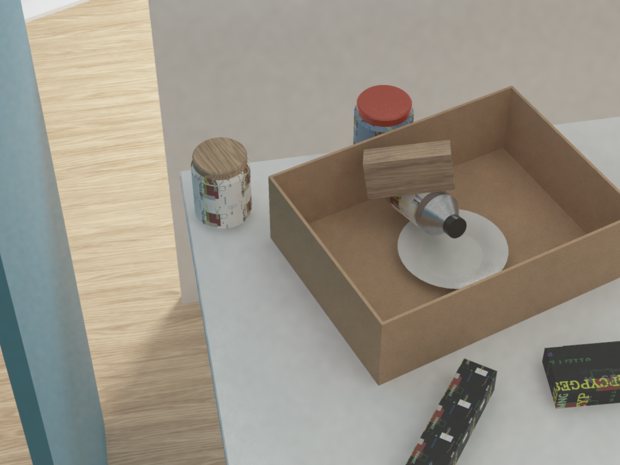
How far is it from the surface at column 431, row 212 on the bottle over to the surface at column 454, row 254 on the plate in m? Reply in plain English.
As the crow flies, the surface at column 431, row 212 on the bottle to the surface at column 454, row 254 on the plate is 0.09 m.
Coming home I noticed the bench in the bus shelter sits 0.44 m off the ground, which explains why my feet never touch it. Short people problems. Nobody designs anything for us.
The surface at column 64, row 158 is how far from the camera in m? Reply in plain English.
Along the camera's viewing axis, the surface at column 64, row 158 is 2.86 m out.
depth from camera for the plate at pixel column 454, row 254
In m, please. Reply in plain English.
The range from the camera to the plate at pixel column 454, row 254 is 1.81 m.
